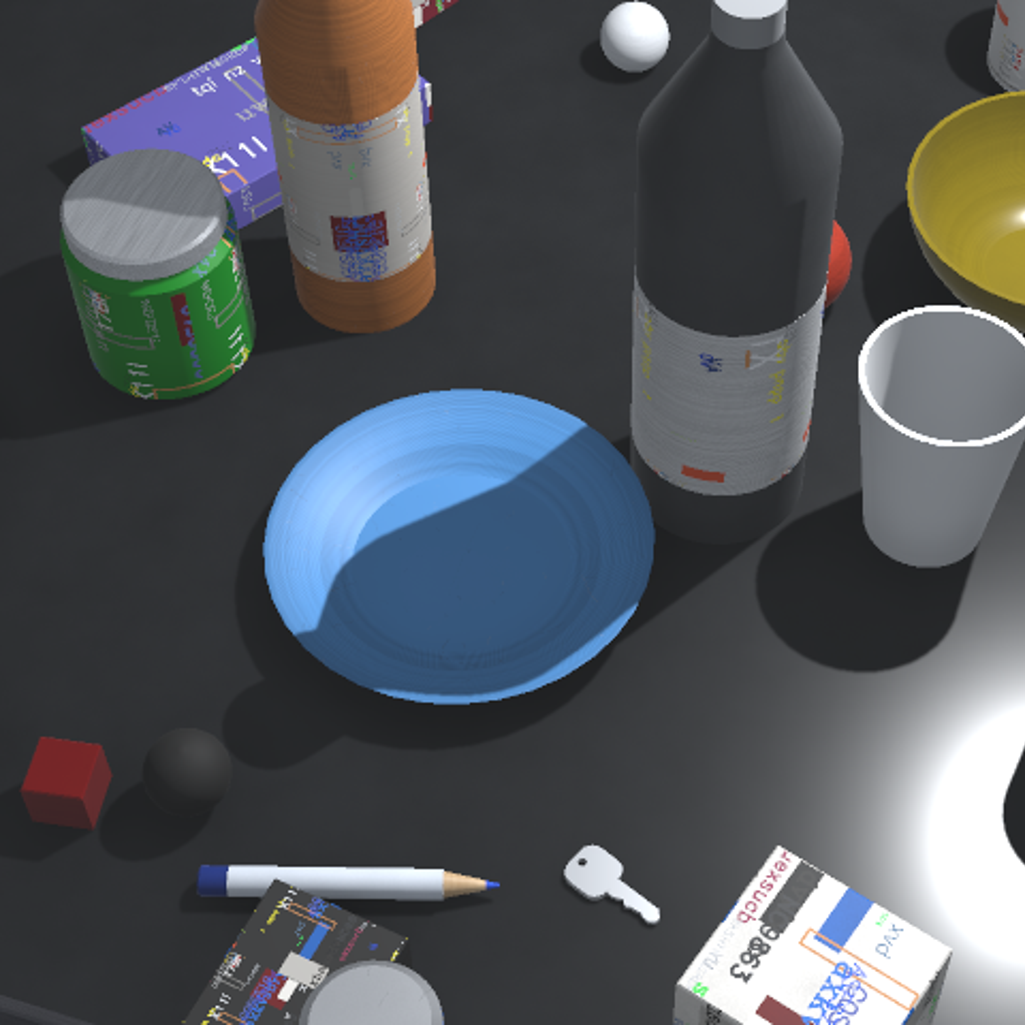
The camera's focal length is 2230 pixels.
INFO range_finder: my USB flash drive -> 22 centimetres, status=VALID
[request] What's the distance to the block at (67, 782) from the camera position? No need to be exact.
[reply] Relative to the camera, the block at (67, 782) sits at a depth of 99 centimetres.
